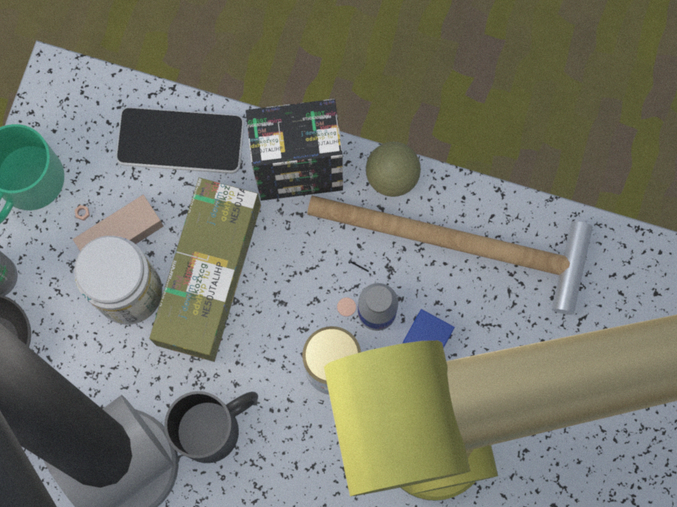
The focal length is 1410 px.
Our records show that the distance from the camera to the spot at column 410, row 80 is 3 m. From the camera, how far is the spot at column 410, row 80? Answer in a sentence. I'll go with the given 3 m.
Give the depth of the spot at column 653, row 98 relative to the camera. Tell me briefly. Depth: 2.989 m.
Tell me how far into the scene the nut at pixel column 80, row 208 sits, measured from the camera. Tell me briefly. Depth: 2.049 m.
